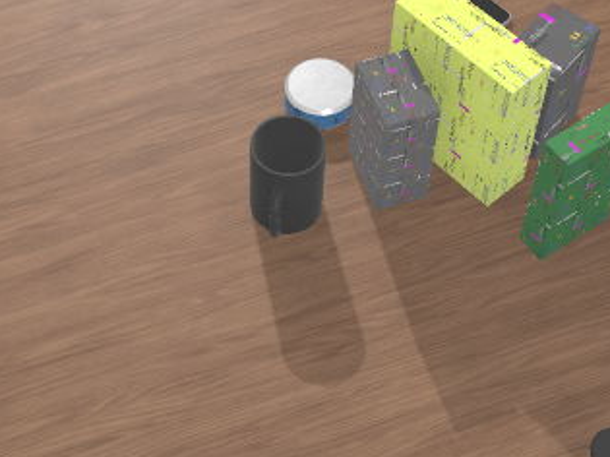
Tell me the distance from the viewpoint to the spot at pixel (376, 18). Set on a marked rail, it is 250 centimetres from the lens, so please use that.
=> 250 centimetres.
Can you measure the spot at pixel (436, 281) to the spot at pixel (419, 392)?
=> About 18 centimetres.
